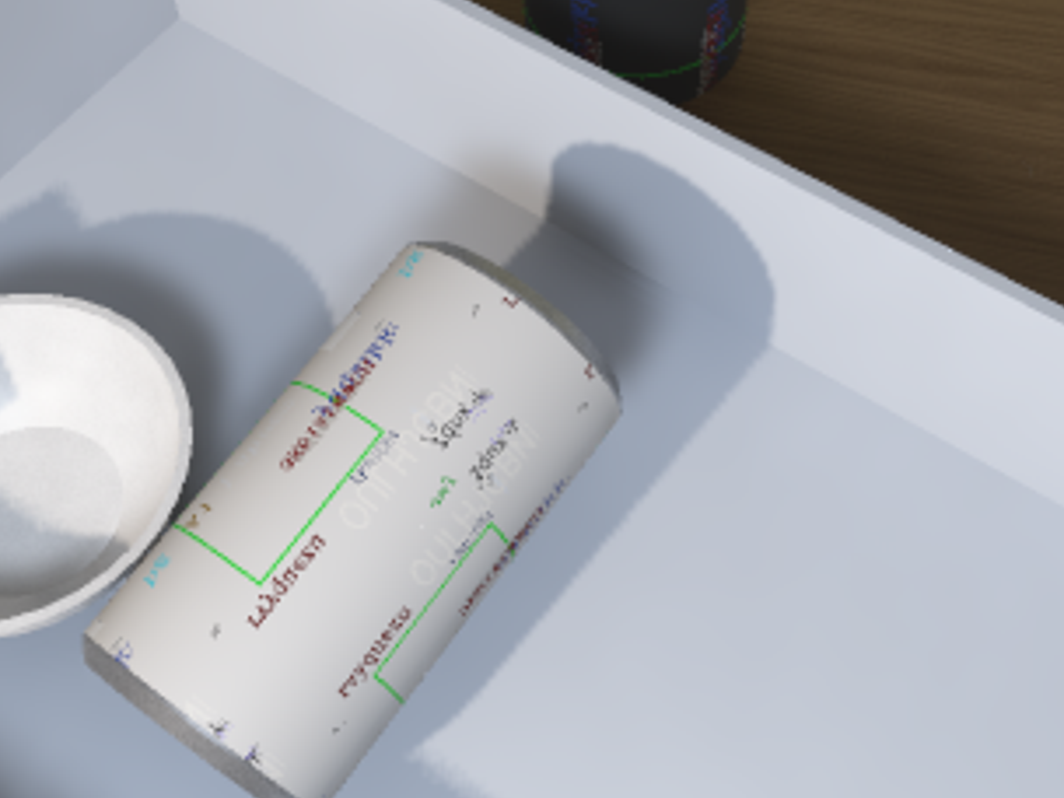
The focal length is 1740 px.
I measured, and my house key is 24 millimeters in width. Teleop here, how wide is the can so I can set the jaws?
I'd estimate 62 millimeters.
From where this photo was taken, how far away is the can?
That's 370 millimeters.
